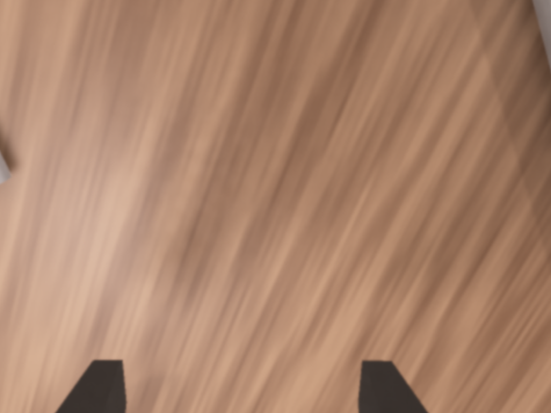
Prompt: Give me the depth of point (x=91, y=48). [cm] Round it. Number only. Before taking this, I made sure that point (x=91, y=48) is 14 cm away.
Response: 14

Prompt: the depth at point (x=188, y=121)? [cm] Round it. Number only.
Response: 15

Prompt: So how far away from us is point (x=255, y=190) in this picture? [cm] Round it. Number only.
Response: 16

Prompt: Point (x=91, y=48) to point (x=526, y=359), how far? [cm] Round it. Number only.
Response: 15

